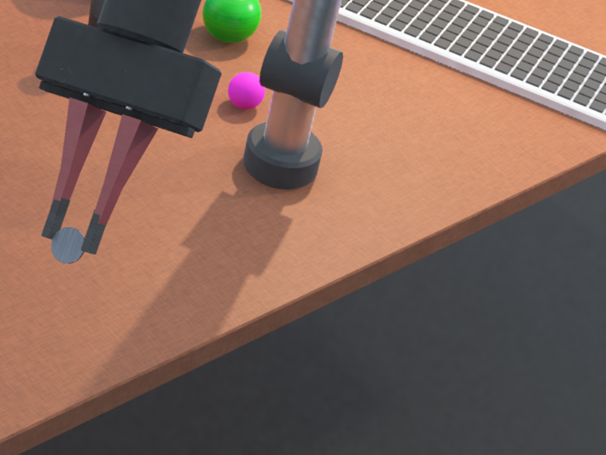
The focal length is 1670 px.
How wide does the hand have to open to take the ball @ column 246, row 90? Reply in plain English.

That'd be about 3.8cm.

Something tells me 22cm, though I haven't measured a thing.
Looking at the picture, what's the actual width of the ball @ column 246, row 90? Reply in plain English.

Roughly 3.8cm.

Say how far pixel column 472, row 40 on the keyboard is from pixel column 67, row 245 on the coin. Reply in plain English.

Roughly 91cm.

